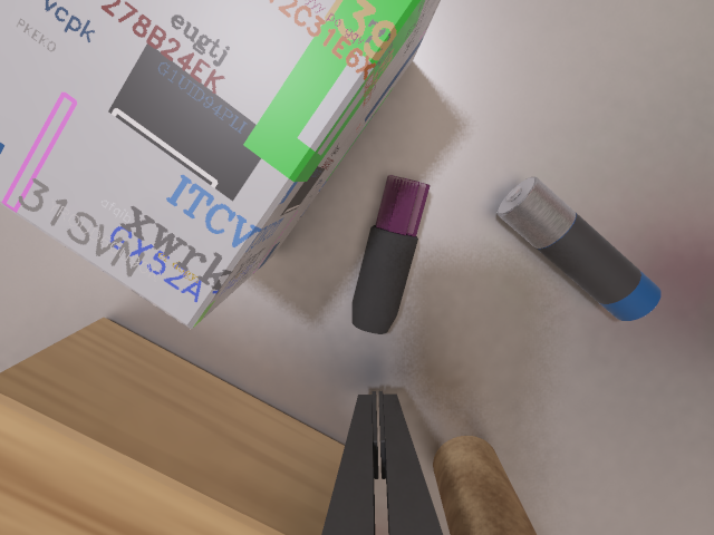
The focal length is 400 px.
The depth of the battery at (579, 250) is 108 mm.
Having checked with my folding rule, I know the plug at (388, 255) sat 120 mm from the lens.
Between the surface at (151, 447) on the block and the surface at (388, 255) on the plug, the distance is 82 mm.
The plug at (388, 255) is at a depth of 120 mm.
